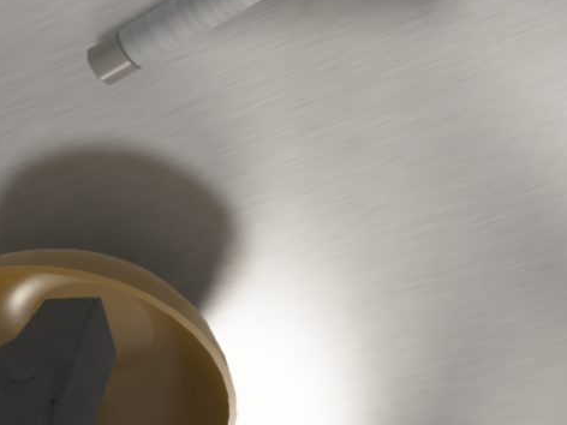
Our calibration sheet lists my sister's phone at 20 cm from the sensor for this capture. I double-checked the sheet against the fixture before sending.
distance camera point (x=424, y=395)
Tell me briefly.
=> The camera sees point (x=424, y=395) at a depth of 30.8 cm.
